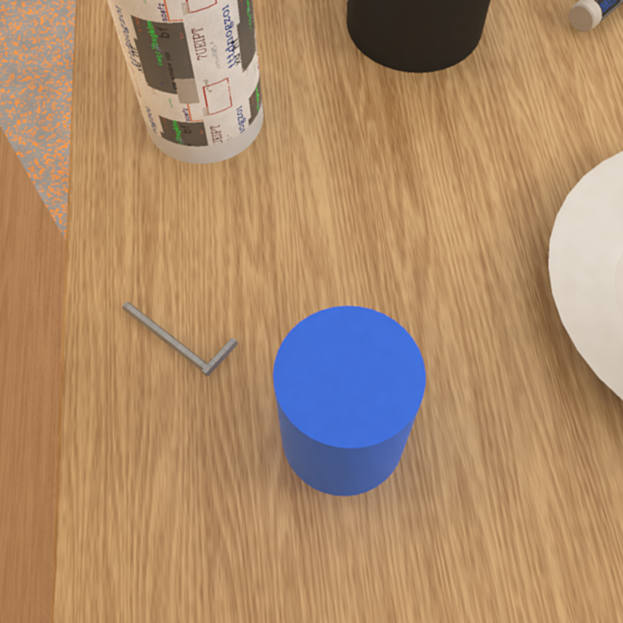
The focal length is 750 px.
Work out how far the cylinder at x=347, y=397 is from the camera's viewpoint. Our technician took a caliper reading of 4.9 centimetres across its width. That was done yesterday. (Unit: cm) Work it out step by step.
Physical span: about 4.9 cm (from the question)
Edge pixels: (274, 373), (412, 424)
Span in pixels = sqrt((412 - 274)^2 + (424 - 373)^2) = 147 px
Depth = focal length * physical span / span in pixels = 750 * 4.9 / 147 = 25.0 cm
